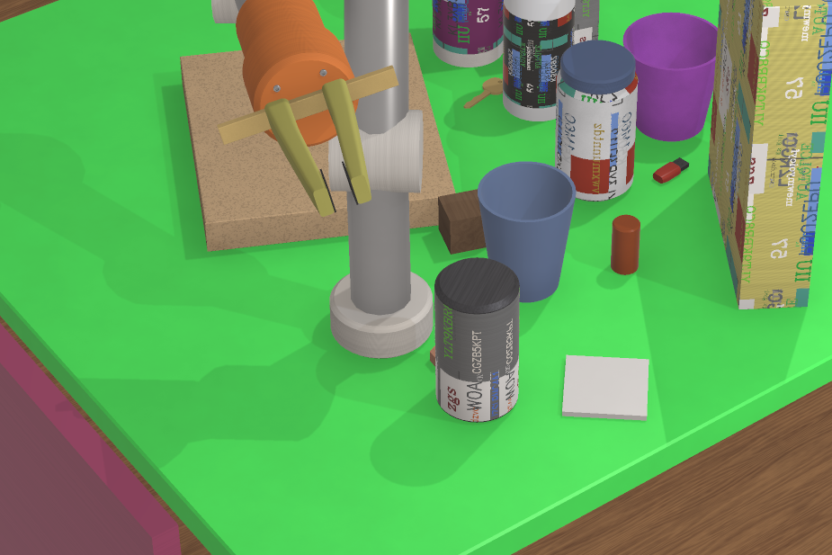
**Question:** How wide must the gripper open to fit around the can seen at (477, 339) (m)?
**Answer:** 0.06 m, roughly.

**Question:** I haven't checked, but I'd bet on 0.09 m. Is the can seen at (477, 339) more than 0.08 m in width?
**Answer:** no

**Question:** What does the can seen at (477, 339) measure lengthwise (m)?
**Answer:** Approximately 0.13 m.

